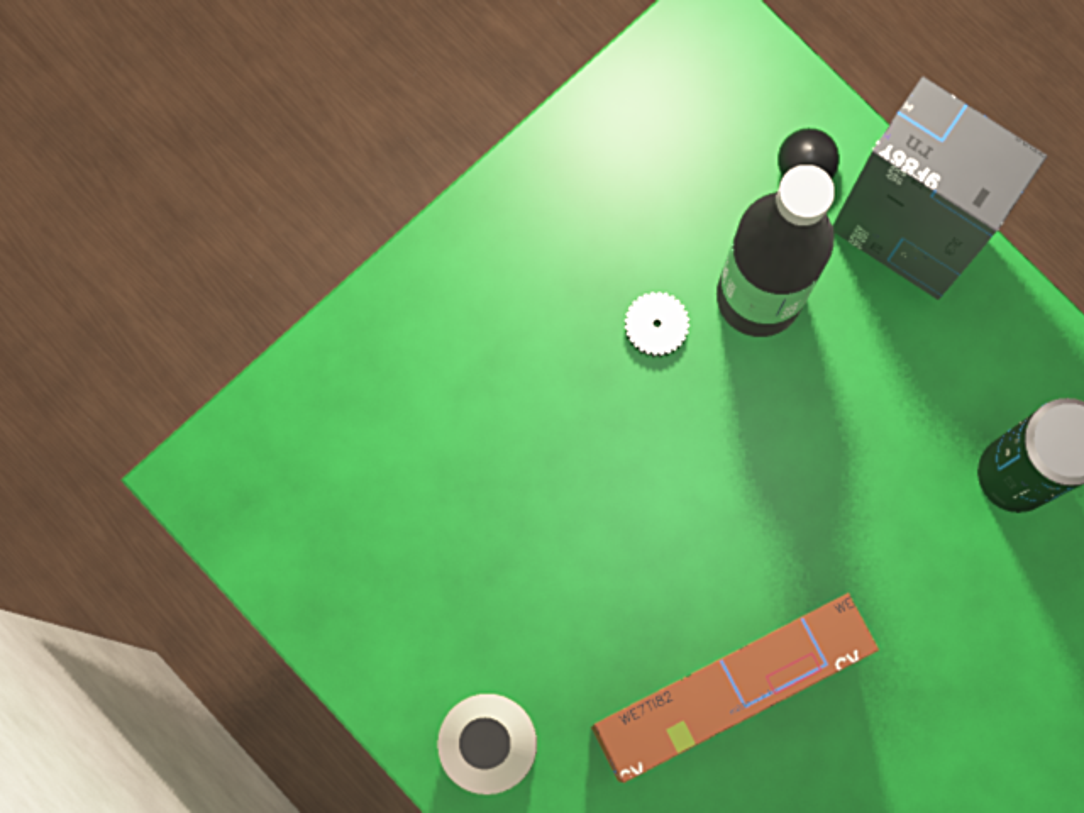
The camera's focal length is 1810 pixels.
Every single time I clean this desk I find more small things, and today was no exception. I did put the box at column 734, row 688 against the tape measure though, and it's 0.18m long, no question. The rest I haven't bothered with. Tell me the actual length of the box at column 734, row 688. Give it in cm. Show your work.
Actual span = 18.0 cm, as given
Answer: 18.0 cm
